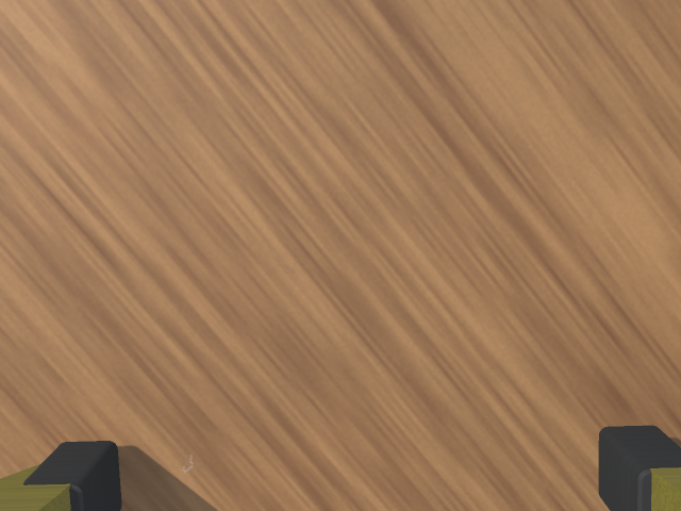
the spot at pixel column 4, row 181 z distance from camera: 0.139 meters
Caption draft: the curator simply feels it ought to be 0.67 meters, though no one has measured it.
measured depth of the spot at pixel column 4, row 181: 0.139 meters
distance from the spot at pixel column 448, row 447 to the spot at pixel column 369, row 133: 0.059 meters
